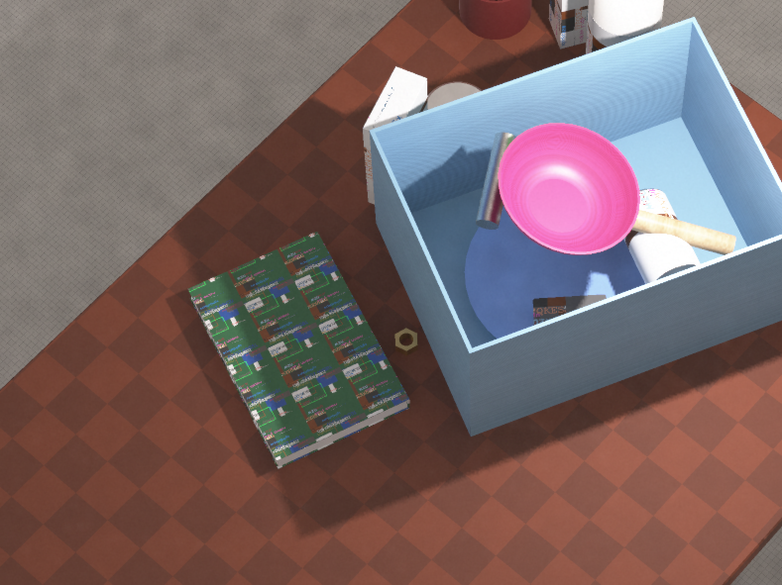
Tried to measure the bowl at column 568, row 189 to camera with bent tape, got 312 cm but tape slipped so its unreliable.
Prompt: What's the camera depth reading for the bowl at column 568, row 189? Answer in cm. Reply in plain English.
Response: Its depth is about 320 cm.

